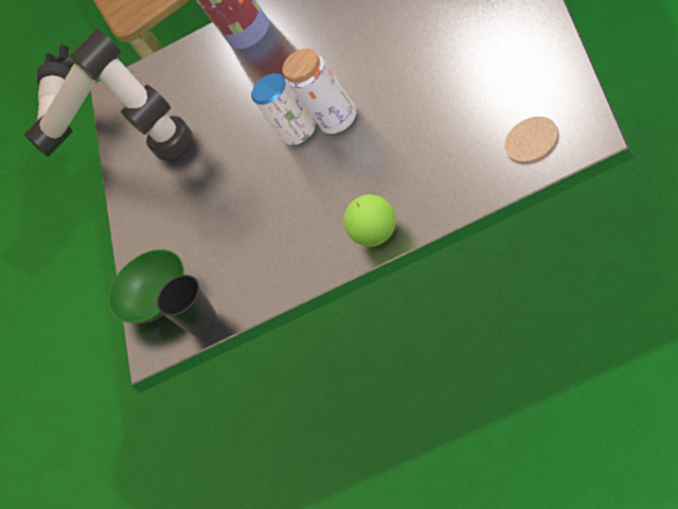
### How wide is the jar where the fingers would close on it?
0.07 meters

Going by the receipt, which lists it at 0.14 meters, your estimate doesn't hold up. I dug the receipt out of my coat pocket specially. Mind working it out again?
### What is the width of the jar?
0.14 meters

